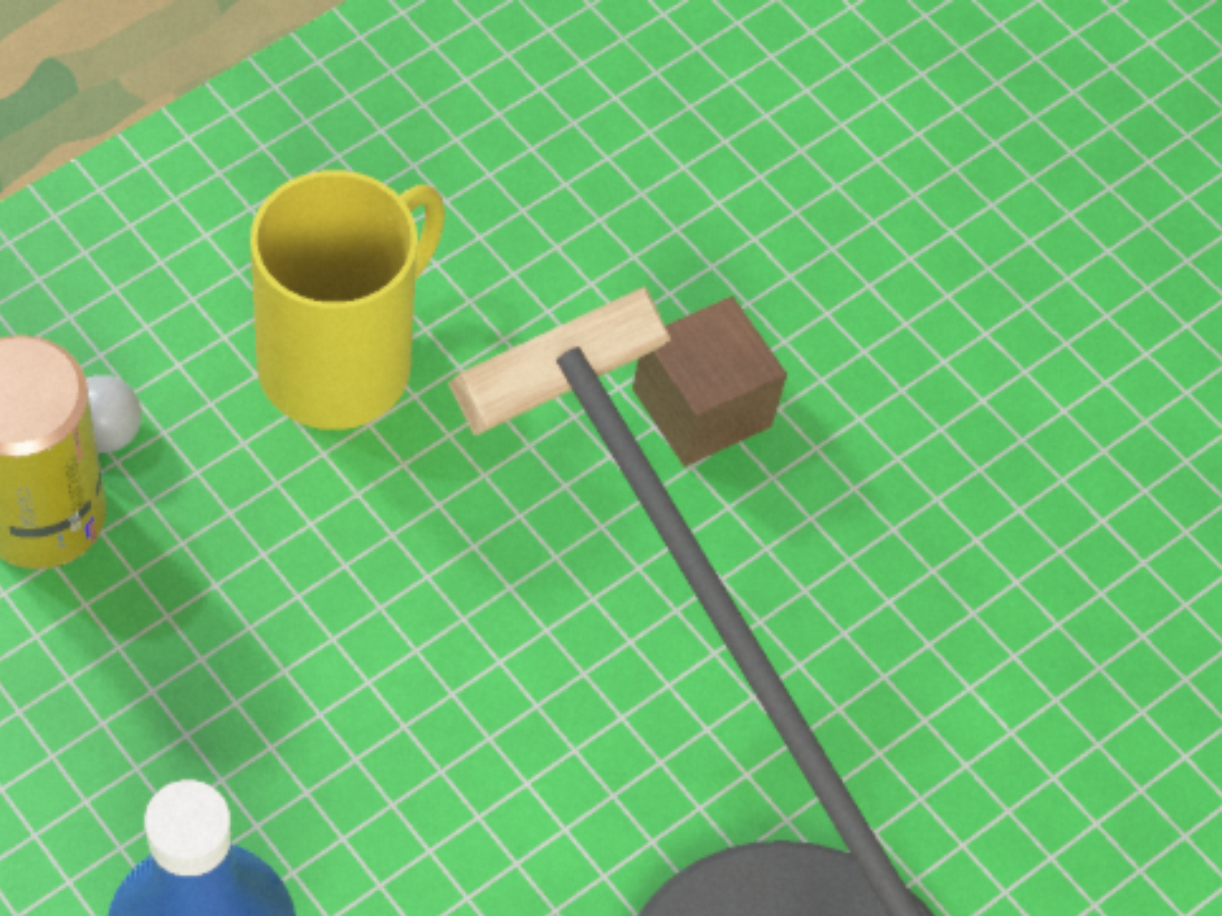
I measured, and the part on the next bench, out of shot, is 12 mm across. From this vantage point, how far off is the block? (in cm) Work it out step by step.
True span ≈ 6.7 cm
Edges: (654, 418), (766, 344)
Span in the image = √((766 − 654)² + (418 − 344)²) = 134 px
Focal length ≈ 2570 px
Depth = focal length × true span ÷ span in the image = 2570 × 6.7 ÷ 134 = 128.5 cm
